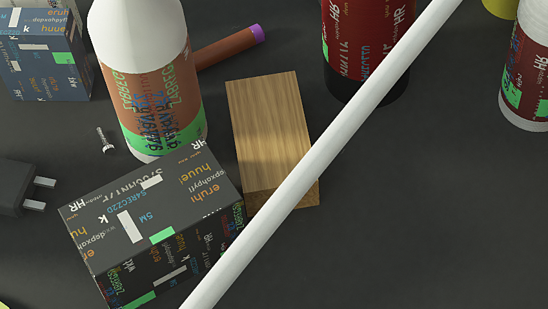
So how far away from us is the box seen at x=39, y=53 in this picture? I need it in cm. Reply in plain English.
Looks like 81.3 centimetres.
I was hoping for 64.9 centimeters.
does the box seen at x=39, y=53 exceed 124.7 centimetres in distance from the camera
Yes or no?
No
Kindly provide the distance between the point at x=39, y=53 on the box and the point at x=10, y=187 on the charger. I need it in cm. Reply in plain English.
Approximately 11.1 centimetres.
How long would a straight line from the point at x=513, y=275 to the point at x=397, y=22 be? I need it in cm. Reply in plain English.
The distance is about 21.6 centimetres.
